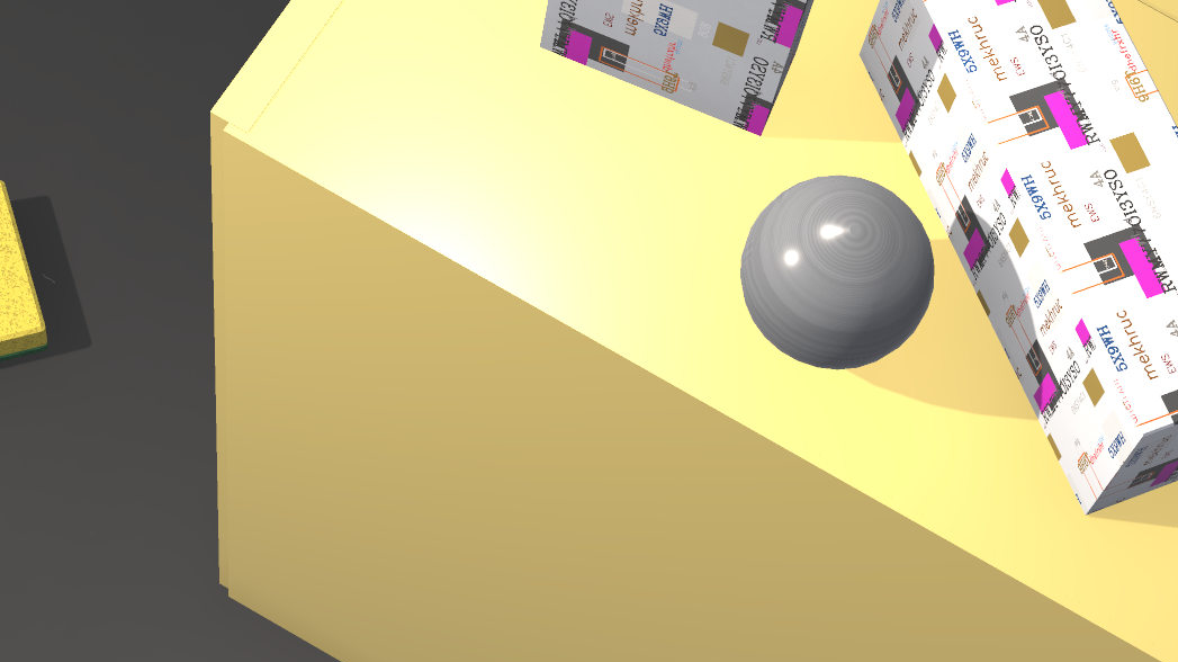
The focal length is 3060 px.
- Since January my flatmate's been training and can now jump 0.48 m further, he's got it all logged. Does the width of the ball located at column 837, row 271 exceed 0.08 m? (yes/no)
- no
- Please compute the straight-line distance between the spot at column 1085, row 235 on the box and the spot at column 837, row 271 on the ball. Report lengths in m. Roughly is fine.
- Looks like 0.08 m.
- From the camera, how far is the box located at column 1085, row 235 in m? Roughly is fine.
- Approximately 1.02 m.
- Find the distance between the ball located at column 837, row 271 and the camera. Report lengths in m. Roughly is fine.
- The camera is 1.02 m from the ball located at column 837, row 271.
